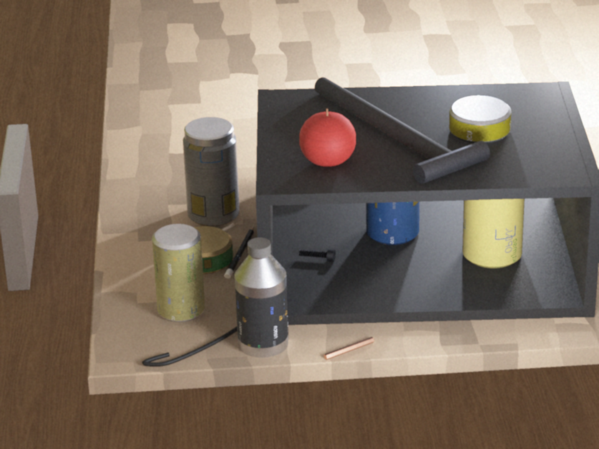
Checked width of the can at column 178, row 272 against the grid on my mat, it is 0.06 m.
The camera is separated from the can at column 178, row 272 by 2.21 m.
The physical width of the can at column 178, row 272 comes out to 0.06 m.
